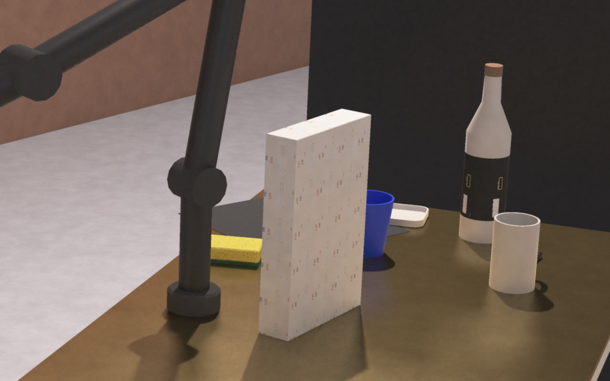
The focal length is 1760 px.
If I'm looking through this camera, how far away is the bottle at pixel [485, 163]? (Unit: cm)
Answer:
294
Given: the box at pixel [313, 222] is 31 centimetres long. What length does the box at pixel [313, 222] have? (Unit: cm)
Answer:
31
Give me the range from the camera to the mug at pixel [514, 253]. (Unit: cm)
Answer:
271
